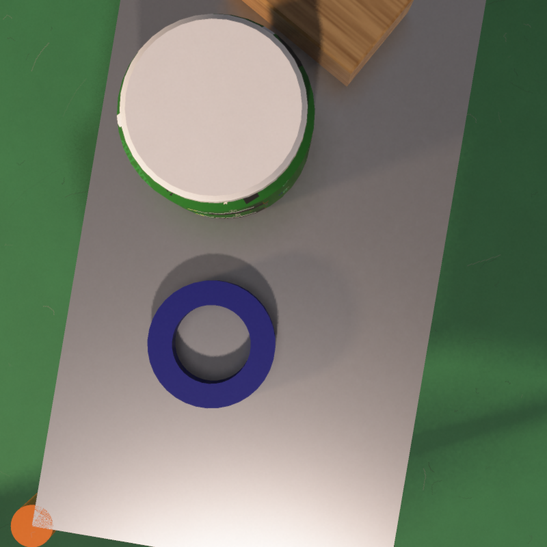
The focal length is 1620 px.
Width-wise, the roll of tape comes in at 0.052 metres.
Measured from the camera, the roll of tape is 0.659 metres away.
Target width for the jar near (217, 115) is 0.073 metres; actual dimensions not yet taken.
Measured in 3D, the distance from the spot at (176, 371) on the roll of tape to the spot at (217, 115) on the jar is 0.135 metres.
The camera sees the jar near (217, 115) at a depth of 0.565 metres.
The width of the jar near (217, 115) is 0.071 metres.
